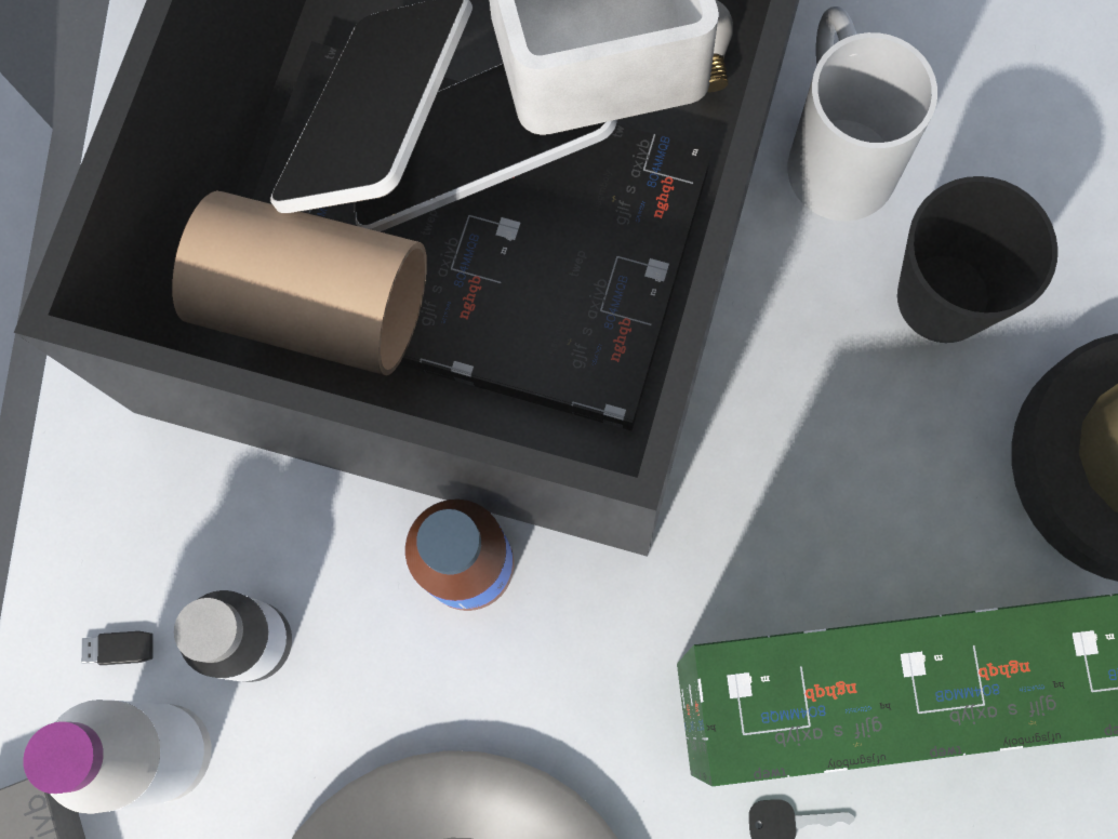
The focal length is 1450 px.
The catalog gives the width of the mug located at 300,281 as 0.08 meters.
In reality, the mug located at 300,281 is 0.08 meters wide.
